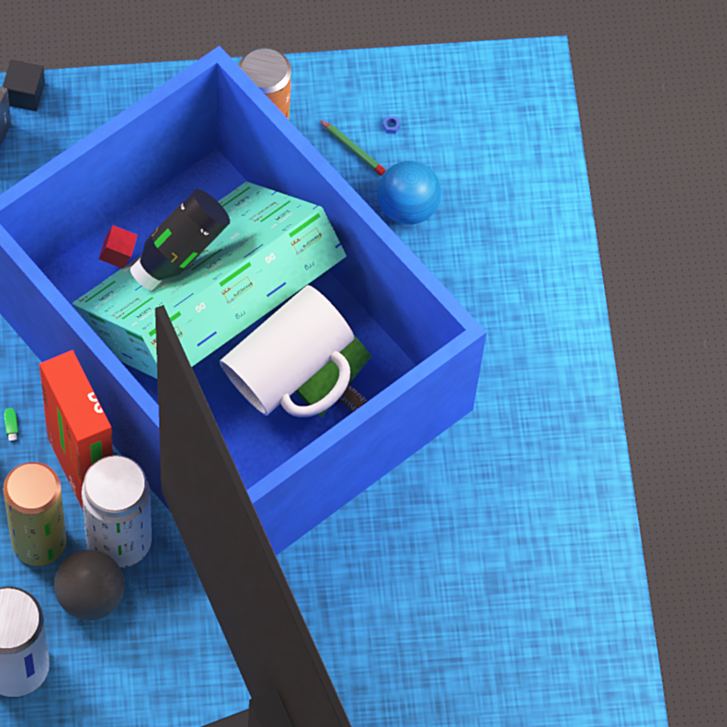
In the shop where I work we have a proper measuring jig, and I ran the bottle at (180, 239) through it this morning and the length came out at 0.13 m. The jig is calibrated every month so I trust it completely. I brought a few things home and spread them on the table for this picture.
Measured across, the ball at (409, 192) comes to 0.08 m.
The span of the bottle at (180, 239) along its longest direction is 0.13 m.
